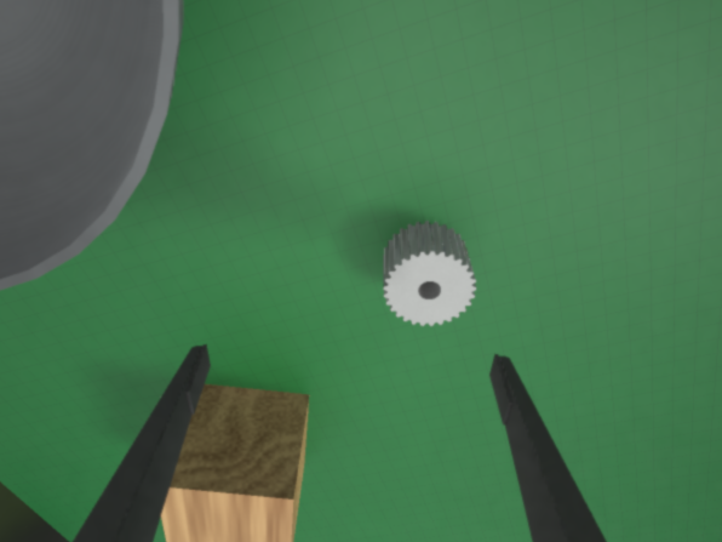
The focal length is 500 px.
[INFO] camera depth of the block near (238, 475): 205 millimetres.
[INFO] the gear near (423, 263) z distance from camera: 175 millimetres.
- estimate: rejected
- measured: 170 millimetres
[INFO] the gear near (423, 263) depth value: 170 millimetres.
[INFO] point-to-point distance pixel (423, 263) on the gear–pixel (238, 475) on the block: 113 millimetres.
